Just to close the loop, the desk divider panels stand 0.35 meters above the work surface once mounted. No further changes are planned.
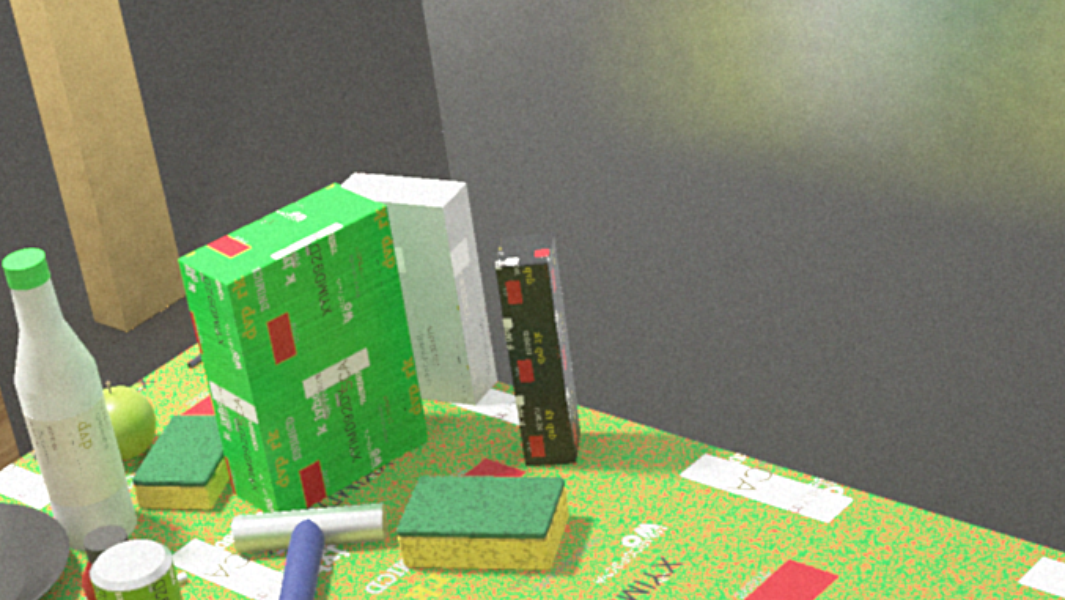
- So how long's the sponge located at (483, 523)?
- It's 0.1 meters long.
